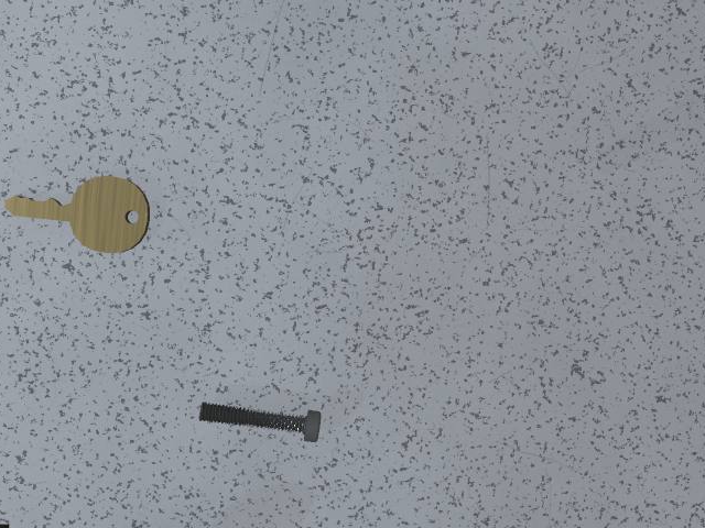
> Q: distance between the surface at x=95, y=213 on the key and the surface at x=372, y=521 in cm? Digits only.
12.8
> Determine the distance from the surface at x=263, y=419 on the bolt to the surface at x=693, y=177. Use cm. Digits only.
15.3
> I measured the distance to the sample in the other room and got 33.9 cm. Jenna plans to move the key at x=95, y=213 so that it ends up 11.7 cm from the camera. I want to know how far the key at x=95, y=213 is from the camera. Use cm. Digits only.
19.8
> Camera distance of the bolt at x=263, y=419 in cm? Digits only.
19.9
